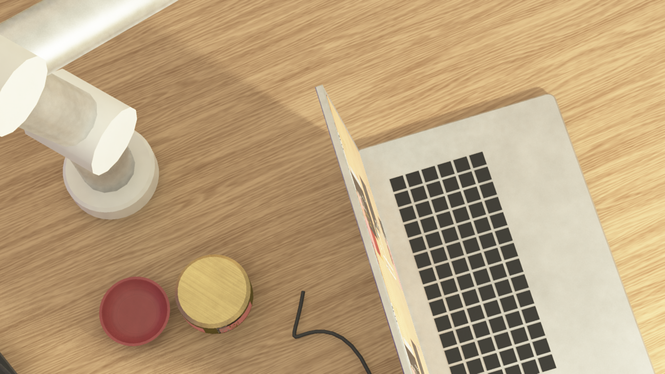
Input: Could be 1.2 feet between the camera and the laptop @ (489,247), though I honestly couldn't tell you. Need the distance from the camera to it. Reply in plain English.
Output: About 6 feet.
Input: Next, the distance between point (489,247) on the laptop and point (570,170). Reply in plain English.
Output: Estimated: 0.4 feet.
